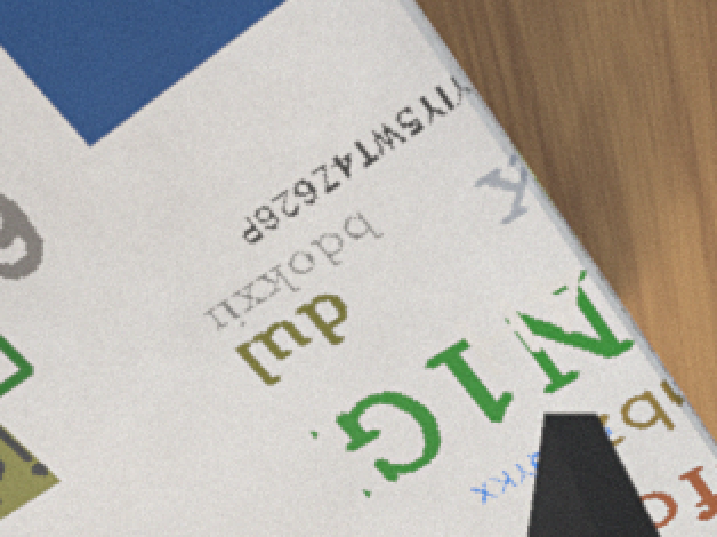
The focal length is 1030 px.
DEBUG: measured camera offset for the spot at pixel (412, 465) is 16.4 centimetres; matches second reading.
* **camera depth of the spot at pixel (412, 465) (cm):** 16.4
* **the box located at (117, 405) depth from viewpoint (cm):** 15.3
